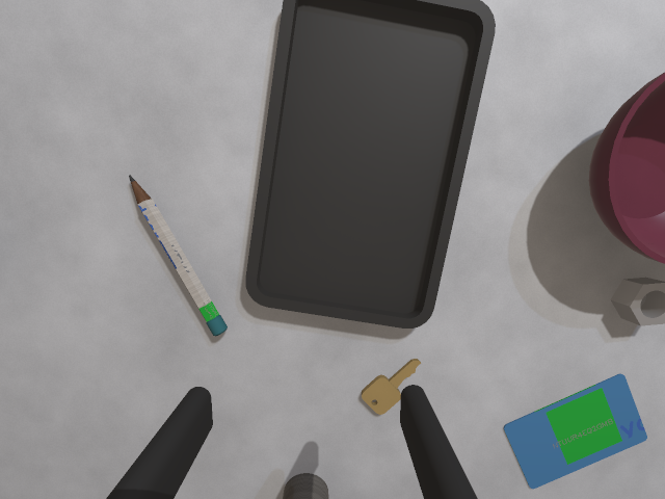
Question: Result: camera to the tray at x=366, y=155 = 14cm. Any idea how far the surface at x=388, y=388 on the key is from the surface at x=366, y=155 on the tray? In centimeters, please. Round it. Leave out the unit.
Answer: 11

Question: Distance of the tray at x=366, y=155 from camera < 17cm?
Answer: Yes.

